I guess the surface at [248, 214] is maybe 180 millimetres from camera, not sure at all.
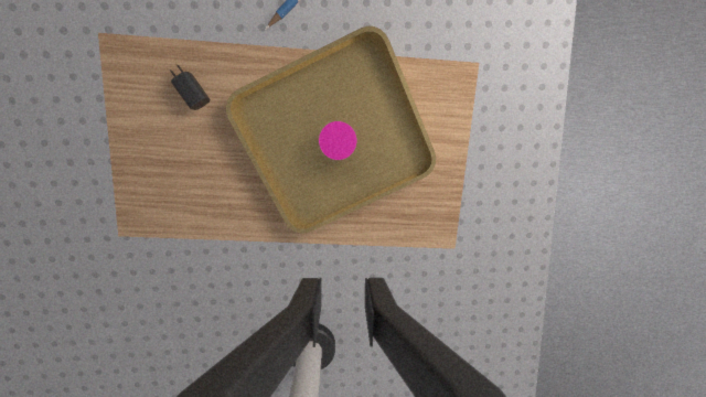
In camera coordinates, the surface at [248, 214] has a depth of 466 millimetres.
